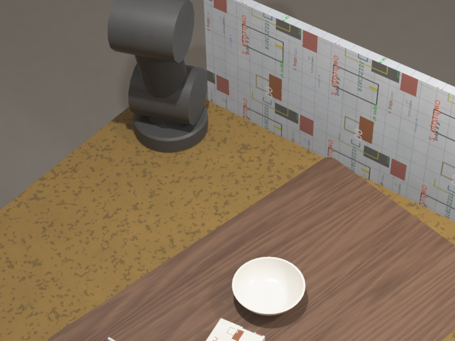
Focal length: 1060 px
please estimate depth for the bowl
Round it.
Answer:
171 cm
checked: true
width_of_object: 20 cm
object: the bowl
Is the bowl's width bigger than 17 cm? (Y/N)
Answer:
Y
